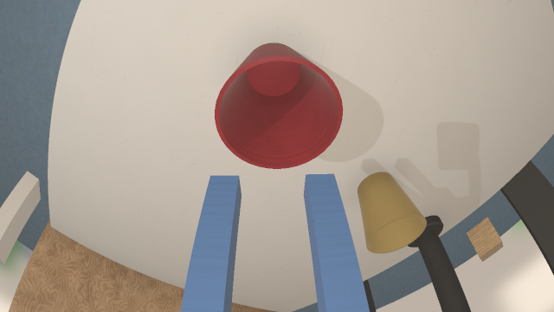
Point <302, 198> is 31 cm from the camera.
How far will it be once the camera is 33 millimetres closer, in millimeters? 277 millimetres.
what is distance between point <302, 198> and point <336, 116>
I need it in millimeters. About 185 millimetres.
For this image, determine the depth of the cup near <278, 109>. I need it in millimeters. About 204 millimetres.
